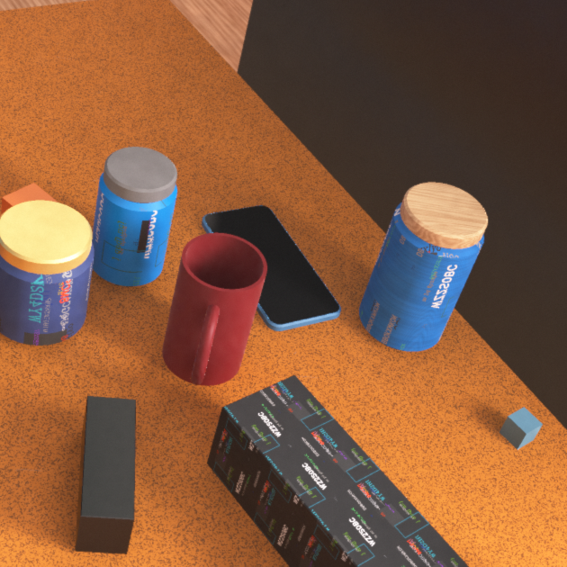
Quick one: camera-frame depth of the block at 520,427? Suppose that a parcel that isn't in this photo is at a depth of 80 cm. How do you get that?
True span ≈ 2.8 cm
Opposite edges: (508, 415), (532, 439)
Apparent span = √((532 − 508)² + (439 − 415)²) = 34 px
Focal length ≈ 1090 px
Depth = focal length × true span / apparent span = 1090 × 2.8 / 34 = 89.8 cm
